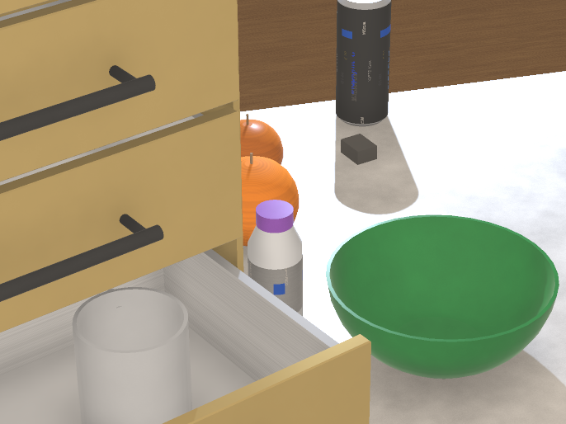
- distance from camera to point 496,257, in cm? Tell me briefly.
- About 133 cm.
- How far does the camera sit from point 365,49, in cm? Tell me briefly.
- Point 365,49 sits about 157.6 cm away.
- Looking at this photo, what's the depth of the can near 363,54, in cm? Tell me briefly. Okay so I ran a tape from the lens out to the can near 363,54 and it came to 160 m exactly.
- About 157.9 cm, going by the photo. Is 160 m a typo?
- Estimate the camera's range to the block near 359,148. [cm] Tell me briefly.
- Looks like 155.4 cm.
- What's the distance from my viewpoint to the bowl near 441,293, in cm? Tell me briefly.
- Roughly 134.1 cm from the viewpoint.
